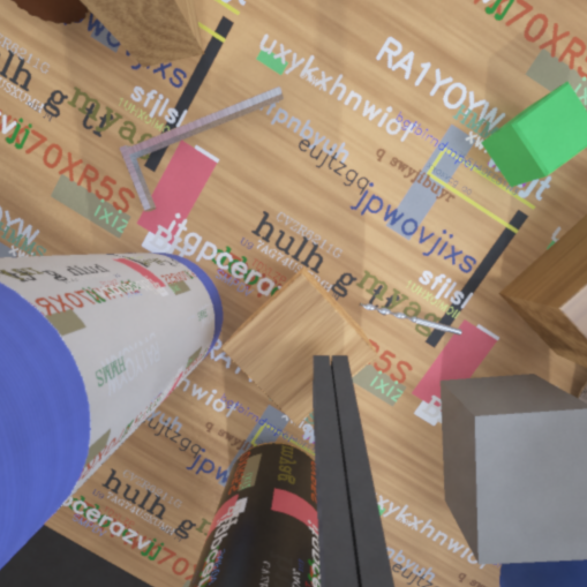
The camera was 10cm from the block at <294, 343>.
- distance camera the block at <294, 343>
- 10cm
